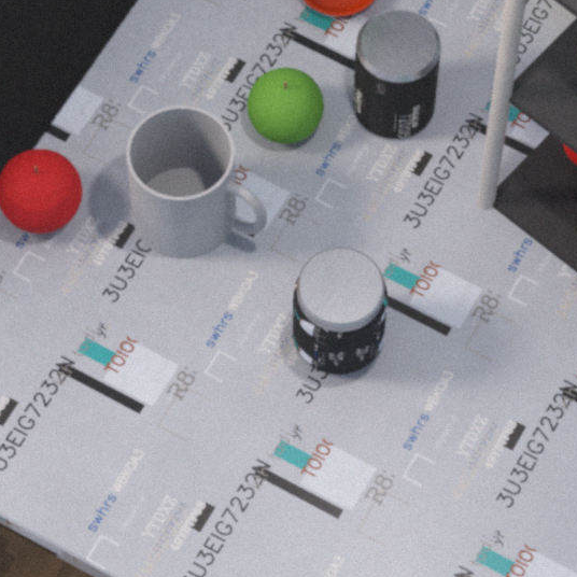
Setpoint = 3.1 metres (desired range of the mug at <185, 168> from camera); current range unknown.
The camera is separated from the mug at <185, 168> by 2.4 metres.
